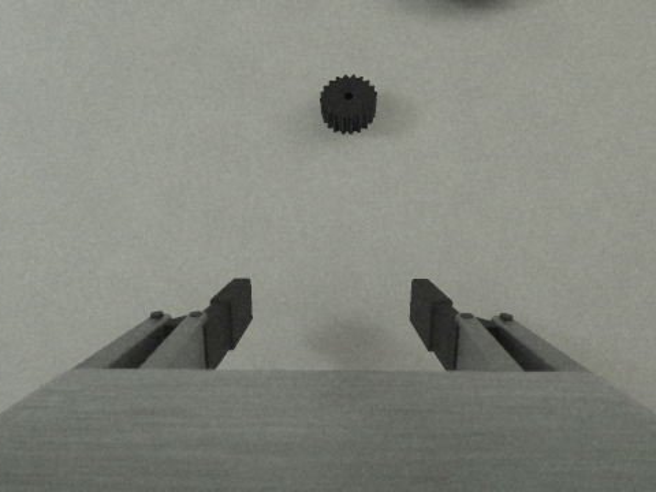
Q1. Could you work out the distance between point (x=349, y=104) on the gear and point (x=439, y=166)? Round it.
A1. I'd say 8 centimetres.

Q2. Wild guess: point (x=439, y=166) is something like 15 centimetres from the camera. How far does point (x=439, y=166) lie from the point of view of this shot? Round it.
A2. Around 22 centimetres.

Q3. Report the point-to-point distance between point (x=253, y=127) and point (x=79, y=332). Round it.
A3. They're about 19 centimetres apart.

